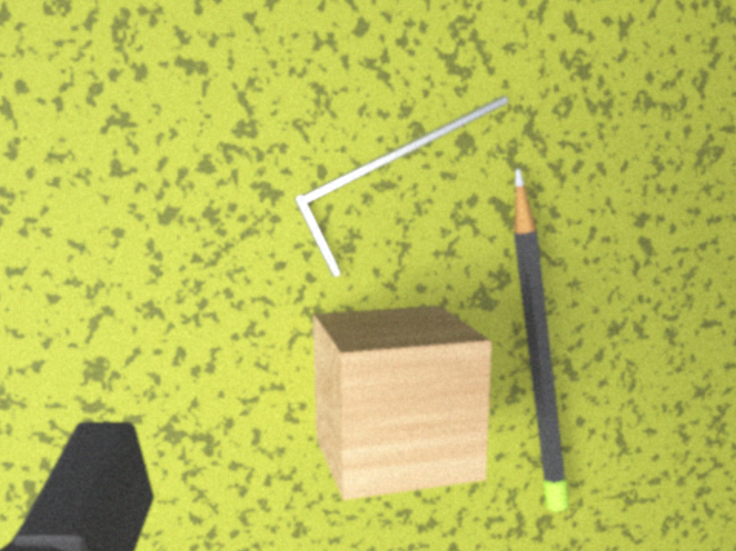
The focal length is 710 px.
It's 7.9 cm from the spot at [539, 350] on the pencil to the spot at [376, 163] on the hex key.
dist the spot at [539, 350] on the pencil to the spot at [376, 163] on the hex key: 7.9 cm
